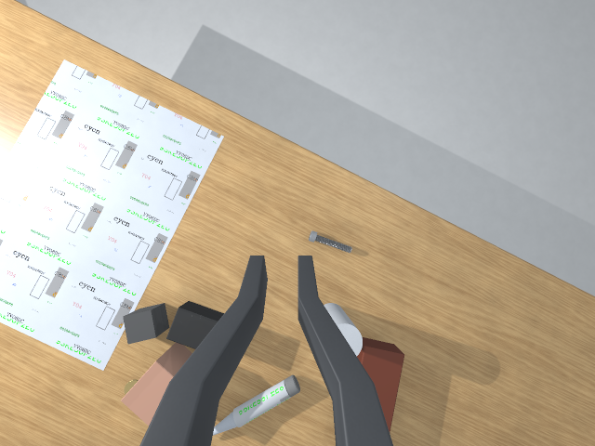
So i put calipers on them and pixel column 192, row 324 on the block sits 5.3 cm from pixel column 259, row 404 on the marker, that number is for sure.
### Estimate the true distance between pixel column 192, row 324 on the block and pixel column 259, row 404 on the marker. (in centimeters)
5.3 cm

